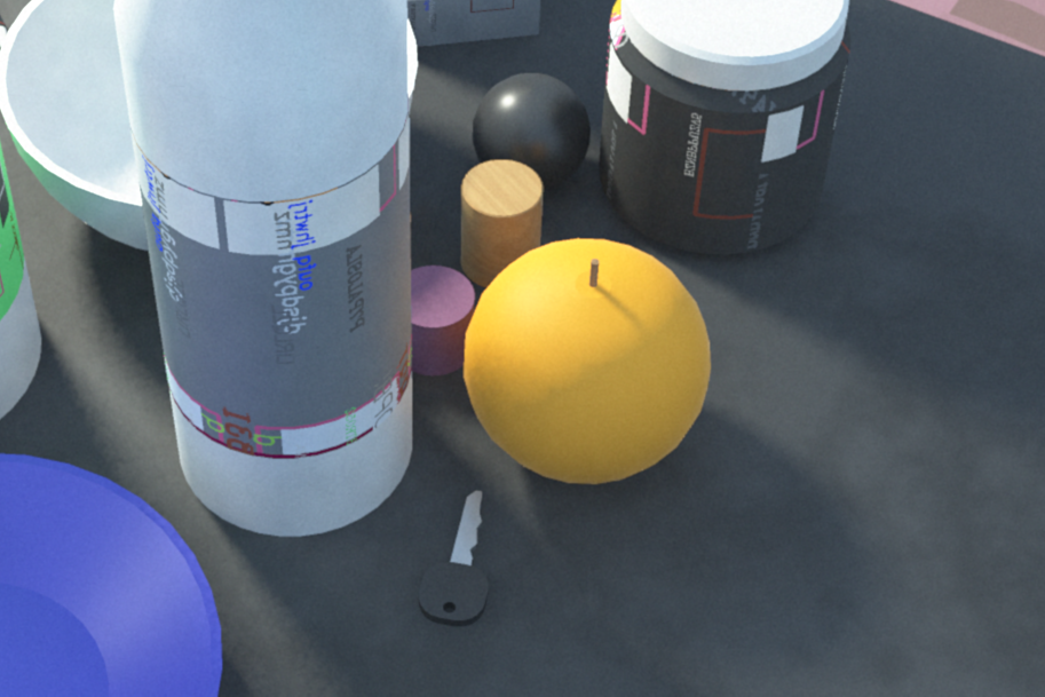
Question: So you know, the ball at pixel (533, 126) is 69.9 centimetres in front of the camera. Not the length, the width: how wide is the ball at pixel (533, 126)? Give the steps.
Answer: Depth = 69.9 cm (from the question)
Edge pixels: (480, 103), (586, 150)
Span in the image = √((586 − 480)² + (150 − 103)²) = 116 px
Focal length ≈ 2050 px
Actual span = depth × span in the image ÷ focal length = 69.9 × 116 ÷ 2050 = 4.0 cm
